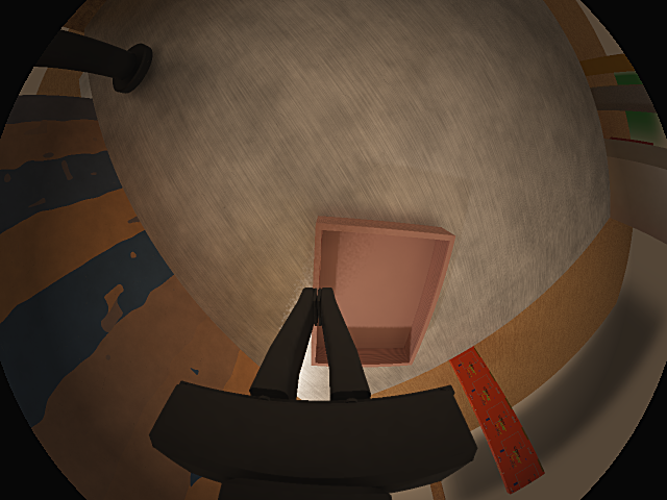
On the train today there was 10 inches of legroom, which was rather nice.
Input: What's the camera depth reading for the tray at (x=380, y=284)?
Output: approximately 11 inches
